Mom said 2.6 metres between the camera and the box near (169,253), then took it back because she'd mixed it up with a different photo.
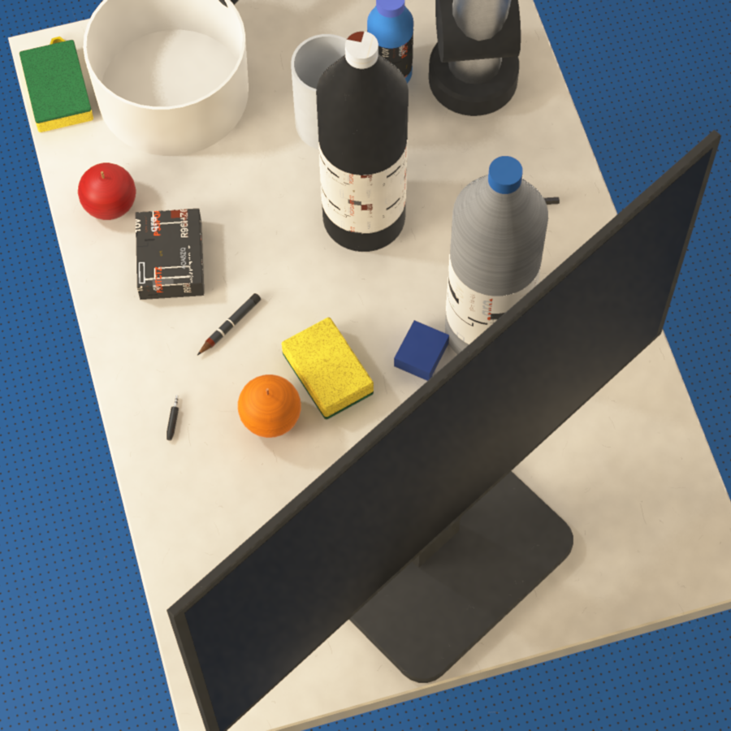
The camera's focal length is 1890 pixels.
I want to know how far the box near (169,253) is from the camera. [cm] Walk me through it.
Actual span ≈ 6.8 cm
Edges: (136, 255), (202, 252)
Span in the image = √((202 - 136)² + (255 - 252)²) = 66 px
Depth = focal length · actual span / span in the image = 1890 · 6.8 / 66 = 194.7 cm
